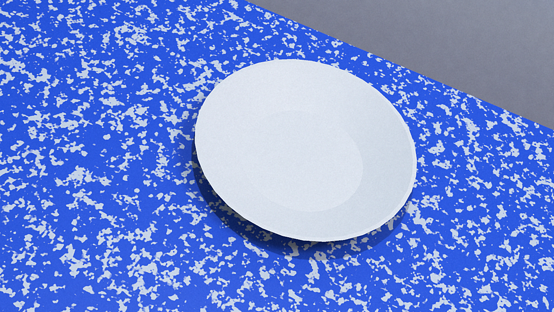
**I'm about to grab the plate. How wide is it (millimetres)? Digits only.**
161

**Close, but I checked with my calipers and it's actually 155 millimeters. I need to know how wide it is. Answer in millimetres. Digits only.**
155

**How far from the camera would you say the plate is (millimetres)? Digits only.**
643

